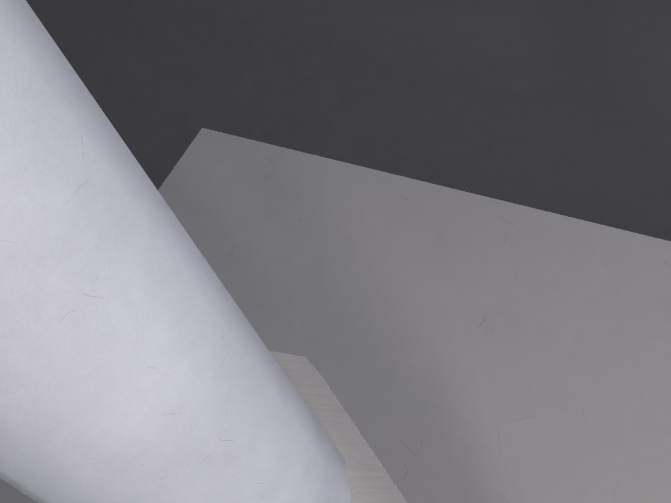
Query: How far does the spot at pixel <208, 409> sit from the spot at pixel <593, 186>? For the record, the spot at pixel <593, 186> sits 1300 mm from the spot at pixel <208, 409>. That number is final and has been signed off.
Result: 1300 mm.
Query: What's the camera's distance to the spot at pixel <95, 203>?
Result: 199 mm.
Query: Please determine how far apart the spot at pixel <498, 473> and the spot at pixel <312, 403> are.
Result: 201 mm.
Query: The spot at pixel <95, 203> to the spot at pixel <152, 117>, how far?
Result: 1533 mm.
